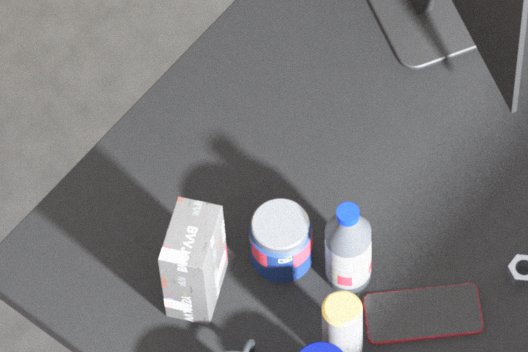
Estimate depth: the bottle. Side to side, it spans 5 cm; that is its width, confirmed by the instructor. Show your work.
True size = 5.0 cm (given)
Edges: (325, 247), (370, 247)
Size in the image = 370 - 325 = 45 px
Focal length ~ 2440 px
Distance = focal length * true size / size in the image = 2440 * 5.0 / 45 = 271.1 cm
